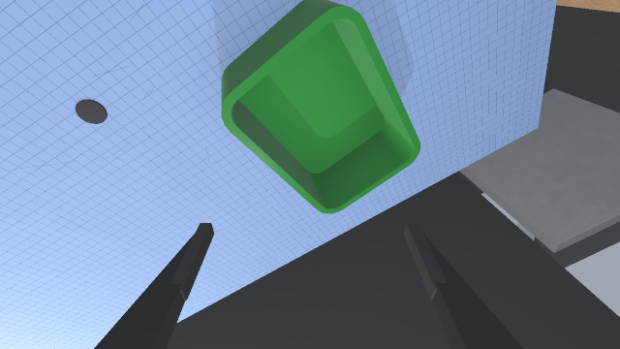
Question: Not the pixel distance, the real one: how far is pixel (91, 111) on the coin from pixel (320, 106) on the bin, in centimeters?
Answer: About 18.6 centimeters.

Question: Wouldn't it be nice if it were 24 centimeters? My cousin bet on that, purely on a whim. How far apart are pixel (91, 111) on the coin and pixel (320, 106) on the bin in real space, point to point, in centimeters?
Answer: About 18.6 centimeters.

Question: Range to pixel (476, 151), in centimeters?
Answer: About 35.2 centimeters.

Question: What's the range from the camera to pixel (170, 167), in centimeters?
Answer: About 25.3 centimeters.

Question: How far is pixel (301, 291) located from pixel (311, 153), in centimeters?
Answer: About 53.4 centimeters.

